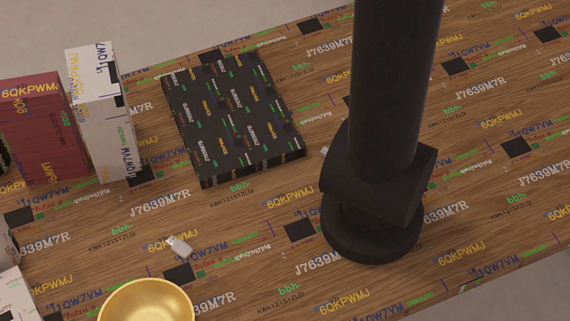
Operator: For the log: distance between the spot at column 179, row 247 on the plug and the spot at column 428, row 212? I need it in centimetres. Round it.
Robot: 34cm
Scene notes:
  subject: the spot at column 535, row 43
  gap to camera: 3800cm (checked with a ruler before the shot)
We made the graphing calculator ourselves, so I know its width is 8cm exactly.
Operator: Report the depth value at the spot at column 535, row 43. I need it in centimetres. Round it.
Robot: It looks closer to 124cm, so I'd double-check that 3800cm.
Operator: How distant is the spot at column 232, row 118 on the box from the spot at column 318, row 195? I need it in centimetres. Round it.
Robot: 17cm
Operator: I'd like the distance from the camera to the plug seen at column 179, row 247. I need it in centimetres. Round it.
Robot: 102cm
